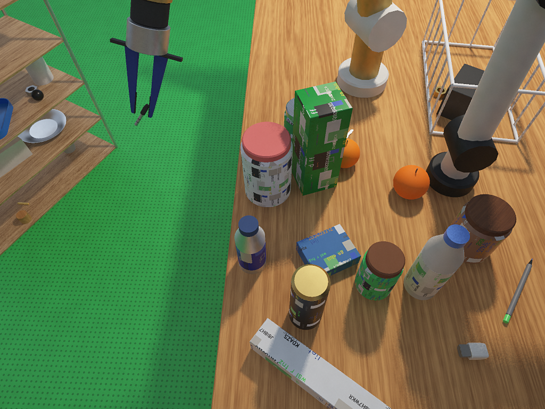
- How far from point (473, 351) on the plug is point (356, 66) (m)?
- 0.62 m
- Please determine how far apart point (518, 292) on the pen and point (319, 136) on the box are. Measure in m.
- 0.414 m
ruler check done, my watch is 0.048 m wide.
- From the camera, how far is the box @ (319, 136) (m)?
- 0.649 m
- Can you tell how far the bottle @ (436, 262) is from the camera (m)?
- 0.56 m
